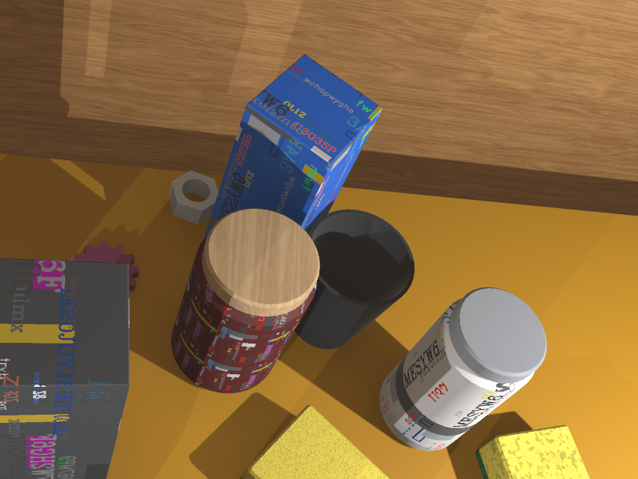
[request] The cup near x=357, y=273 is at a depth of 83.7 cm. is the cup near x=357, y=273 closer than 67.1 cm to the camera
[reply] no
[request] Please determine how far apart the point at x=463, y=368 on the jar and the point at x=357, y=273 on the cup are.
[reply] 20.4 cm
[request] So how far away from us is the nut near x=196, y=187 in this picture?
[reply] 88.2 cm
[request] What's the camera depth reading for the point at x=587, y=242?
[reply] 103.9 cm
